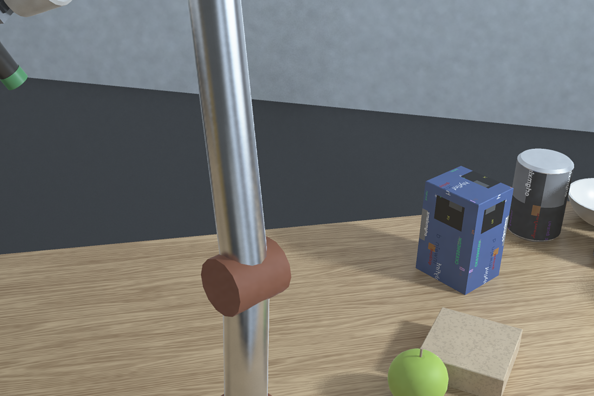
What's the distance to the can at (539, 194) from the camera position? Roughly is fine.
43 inches
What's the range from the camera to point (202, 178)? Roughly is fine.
123 inches
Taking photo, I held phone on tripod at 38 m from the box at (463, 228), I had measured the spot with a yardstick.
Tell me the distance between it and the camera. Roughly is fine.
About 38 inches, going by the photo. Is 38 m a typo?
